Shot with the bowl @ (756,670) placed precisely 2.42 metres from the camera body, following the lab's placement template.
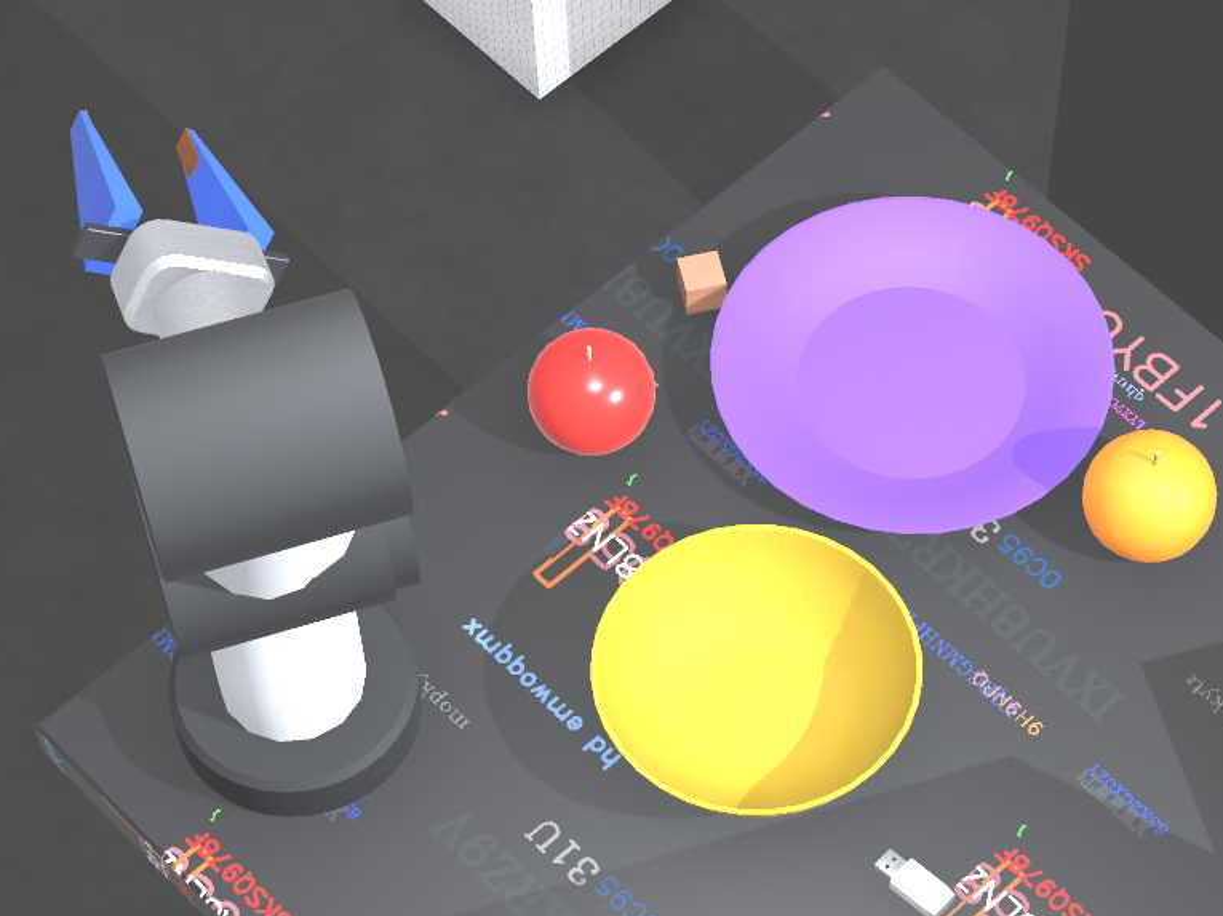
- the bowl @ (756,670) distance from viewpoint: 2.42 metres
